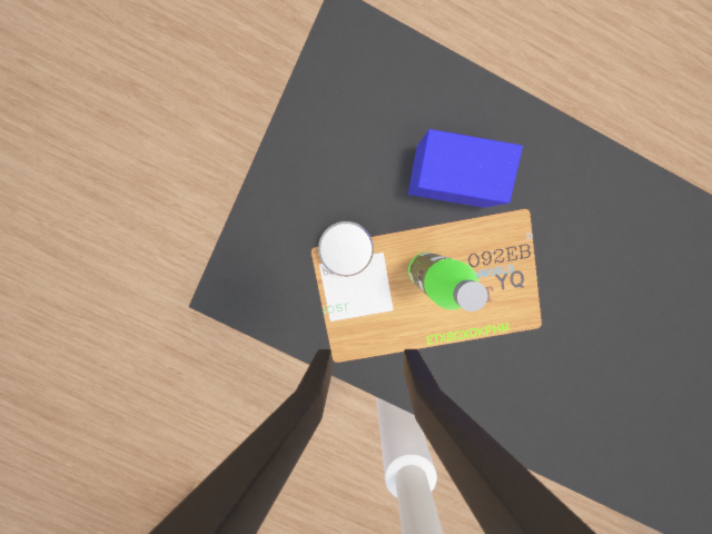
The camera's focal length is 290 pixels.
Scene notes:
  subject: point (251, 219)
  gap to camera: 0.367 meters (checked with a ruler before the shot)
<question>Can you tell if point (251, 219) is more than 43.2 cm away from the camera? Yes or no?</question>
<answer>No</answer>
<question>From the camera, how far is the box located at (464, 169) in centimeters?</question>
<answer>29.8 cm</answer>
